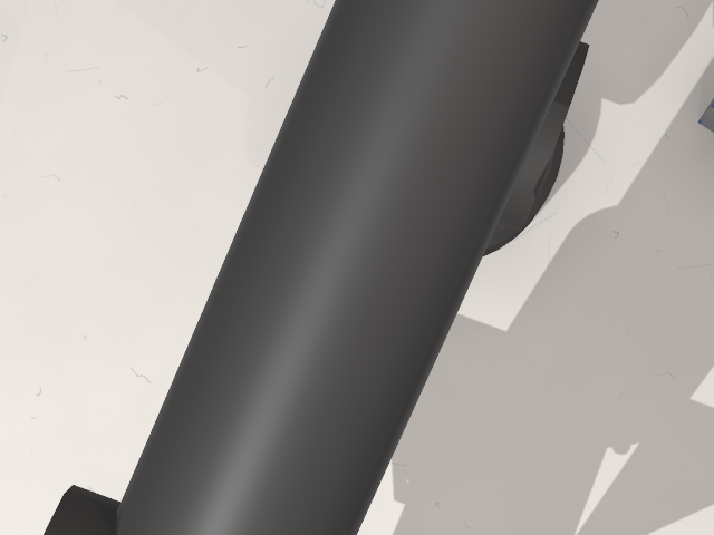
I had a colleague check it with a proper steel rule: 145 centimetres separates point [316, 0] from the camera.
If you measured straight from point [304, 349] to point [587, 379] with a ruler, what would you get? 59.7 centimetres
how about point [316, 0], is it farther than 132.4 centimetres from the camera Yep
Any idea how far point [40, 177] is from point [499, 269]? 23.3 centimetres
